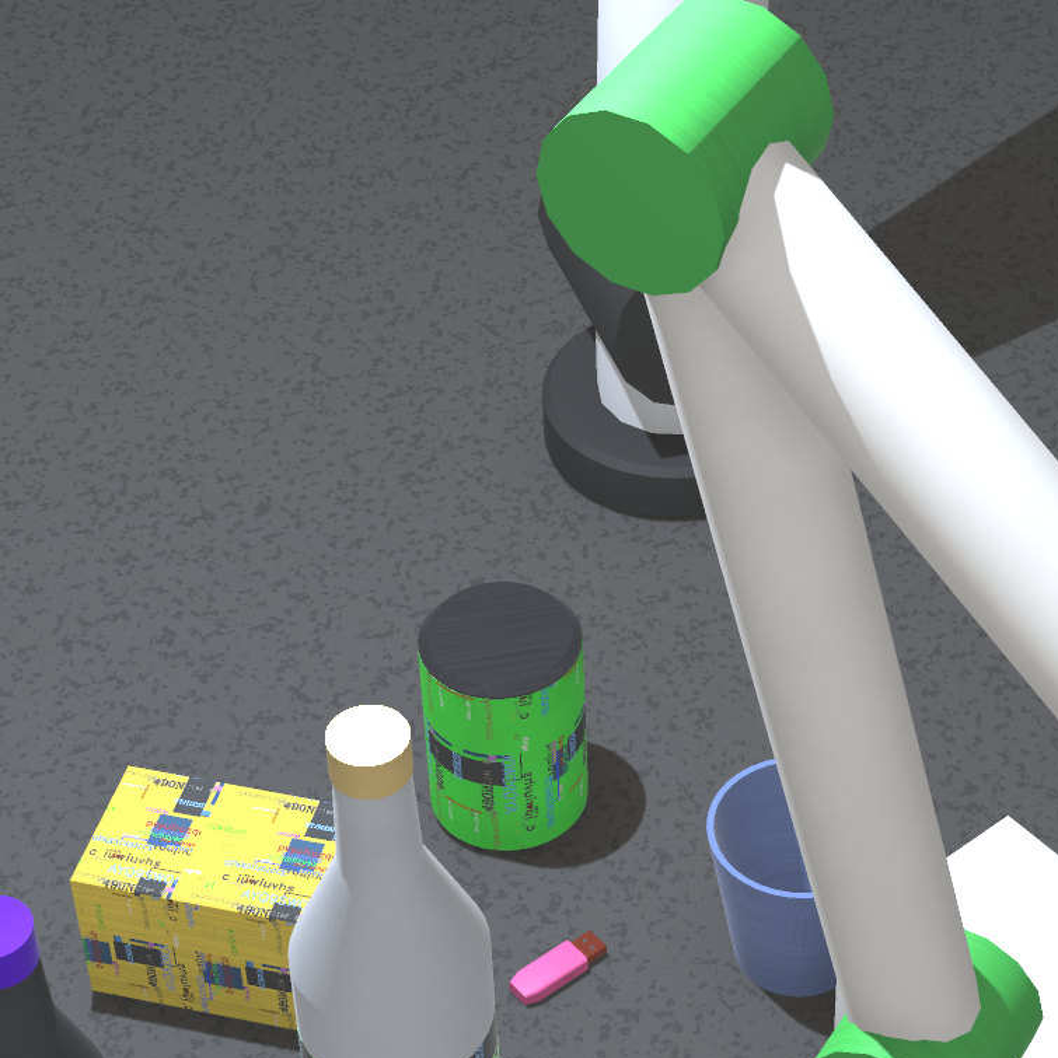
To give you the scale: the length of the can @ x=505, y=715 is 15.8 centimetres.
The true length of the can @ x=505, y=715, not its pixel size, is 15.8 centimetres.
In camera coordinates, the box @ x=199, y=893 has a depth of 170 centimetres.
